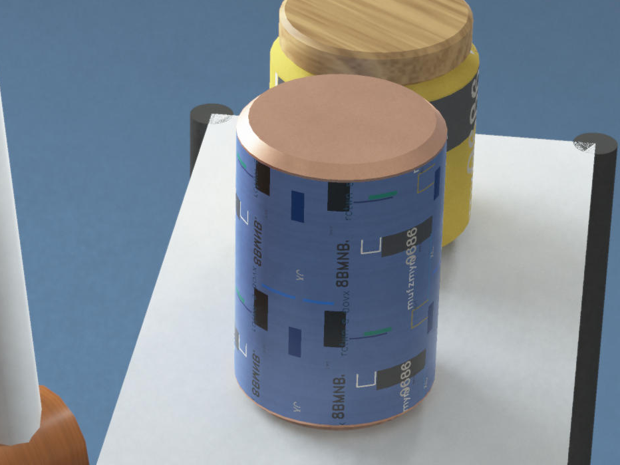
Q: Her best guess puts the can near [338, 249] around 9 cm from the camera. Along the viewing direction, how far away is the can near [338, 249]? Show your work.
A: True size ≈ 7.3 cm
Edge pixels: (234, 249), (441, 254)
Size in pixels = sqrt((441 - 234)^2 + (254 - 249)^2) = 207 px
Focal length ≈ 2890 px
Distance from the camera = focal length * true size / size in pixels = 2890 * 7.3 / 207 = 101.9 cm
